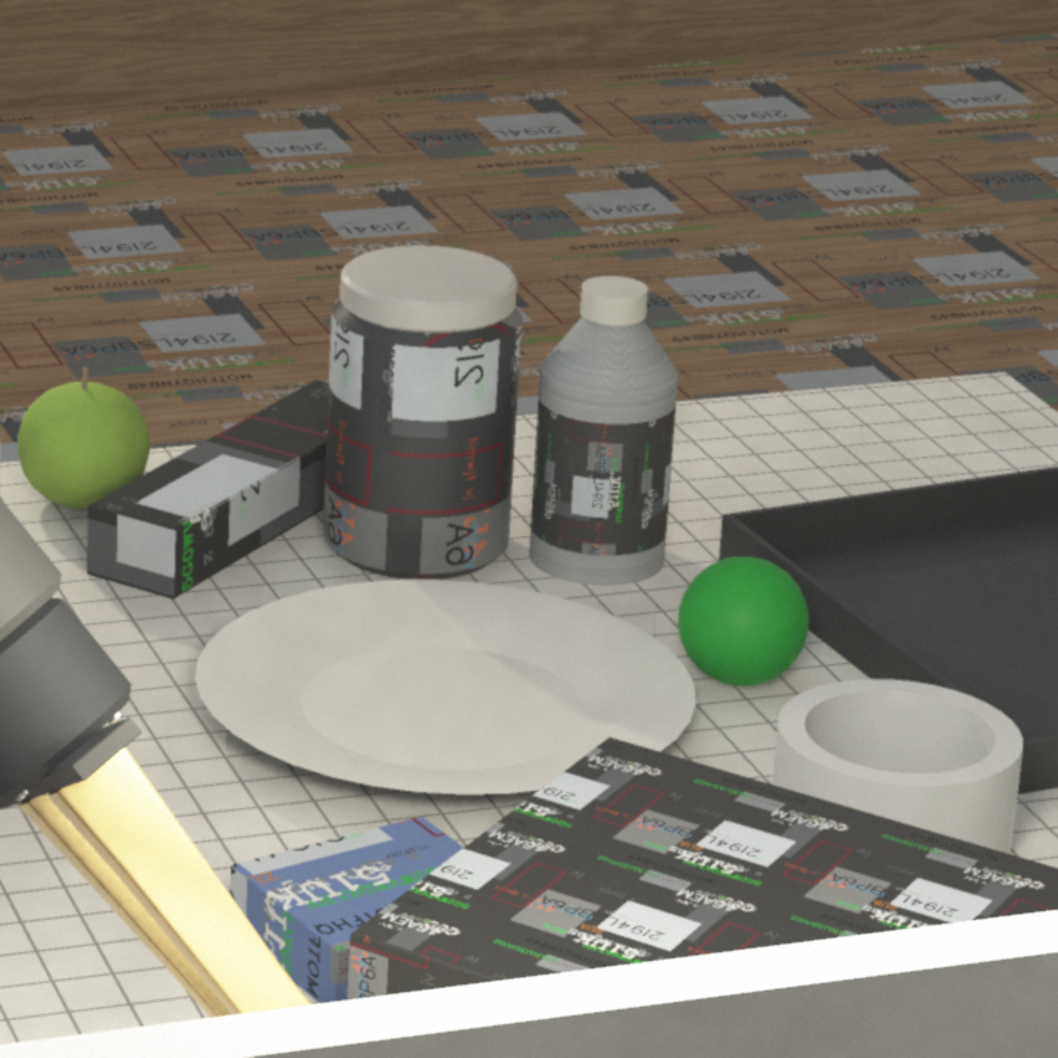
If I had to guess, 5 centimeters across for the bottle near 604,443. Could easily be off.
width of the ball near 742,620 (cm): 6
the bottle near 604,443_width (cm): 6
